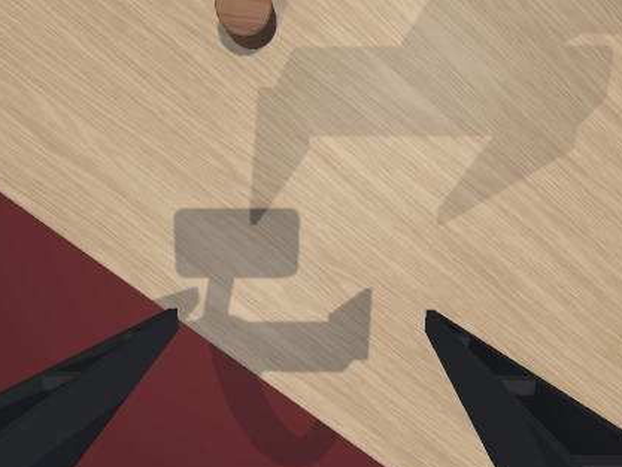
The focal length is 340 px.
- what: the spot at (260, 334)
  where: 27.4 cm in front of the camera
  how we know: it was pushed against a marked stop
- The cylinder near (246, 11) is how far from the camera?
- 20.7 cm
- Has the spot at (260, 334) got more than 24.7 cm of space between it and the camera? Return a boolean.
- True
